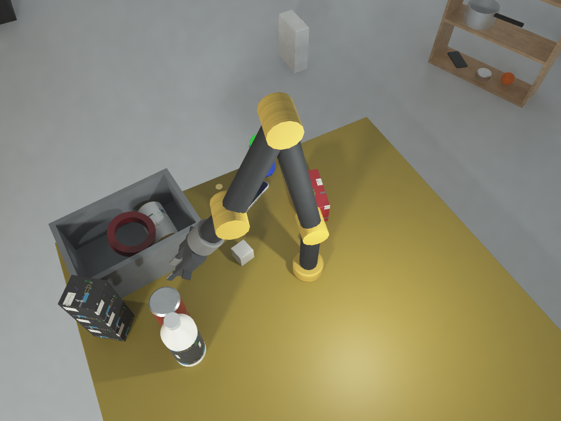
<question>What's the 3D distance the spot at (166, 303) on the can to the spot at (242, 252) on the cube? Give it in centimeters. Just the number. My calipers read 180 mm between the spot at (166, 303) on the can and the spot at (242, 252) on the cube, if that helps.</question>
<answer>18</answer>
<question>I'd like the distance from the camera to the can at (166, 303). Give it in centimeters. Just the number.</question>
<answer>69.5</answer>
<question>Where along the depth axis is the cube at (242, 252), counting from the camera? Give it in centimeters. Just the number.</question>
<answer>81.8</answer>
